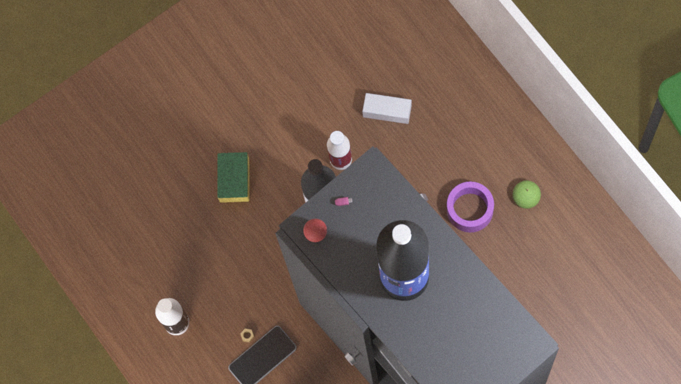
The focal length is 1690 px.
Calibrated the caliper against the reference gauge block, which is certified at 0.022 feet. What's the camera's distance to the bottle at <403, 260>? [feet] 9.2
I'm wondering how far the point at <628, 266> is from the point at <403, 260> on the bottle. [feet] 3.3
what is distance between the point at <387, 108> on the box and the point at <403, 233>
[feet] 3.3
